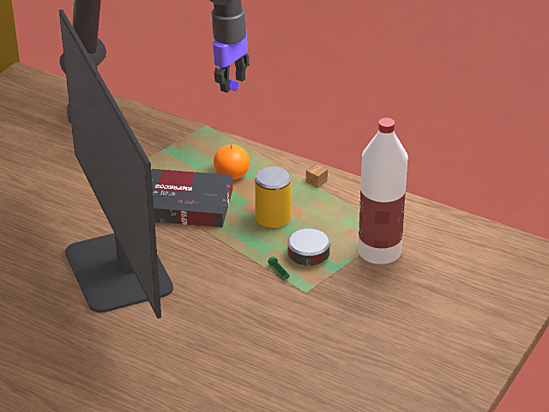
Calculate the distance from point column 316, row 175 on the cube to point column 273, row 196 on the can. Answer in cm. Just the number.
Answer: 18
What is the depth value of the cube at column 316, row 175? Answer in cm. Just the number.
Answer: 298
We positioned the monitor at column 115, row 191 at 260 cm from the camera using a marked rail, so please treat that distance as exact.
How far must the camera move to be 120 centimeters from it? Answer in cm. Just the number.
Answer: 140
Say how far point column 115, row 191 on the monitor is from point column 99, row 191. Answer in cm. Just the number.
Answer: 16
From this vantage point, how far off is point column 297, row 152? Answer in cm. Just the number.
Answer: 456
